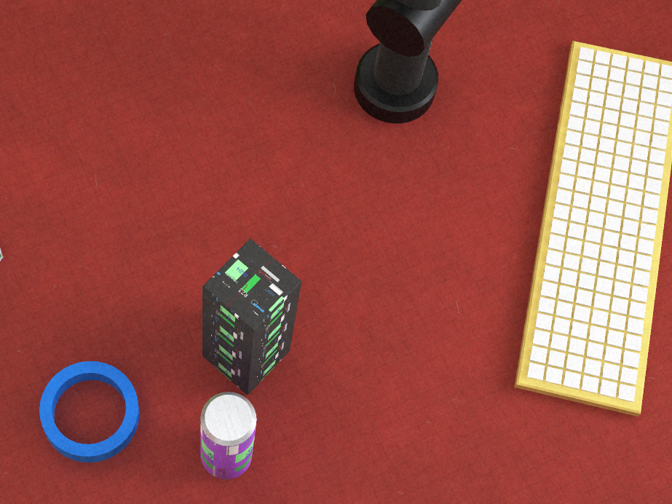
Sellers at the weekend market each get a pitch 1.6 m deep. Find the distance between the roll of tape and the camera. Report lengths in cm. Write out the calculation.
True size ~ 10.2 cm
Edge pixels: (39, 411), (138, 411)
Size in pixels = 138 - 39 = 99 px
Focal length ~ 1390 px
Distance from the camera = focal length * true size / size in pixels = 1390 * 10.2 / 99 = 143.2 cm
